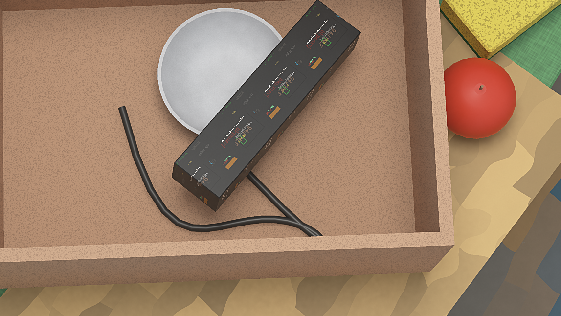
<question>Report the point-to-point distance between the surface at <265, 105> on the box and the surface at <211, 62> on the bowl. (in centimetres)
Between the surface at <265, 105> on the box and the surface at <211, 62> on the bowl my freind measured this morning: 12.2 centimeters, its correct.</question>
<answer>12.2</answer>
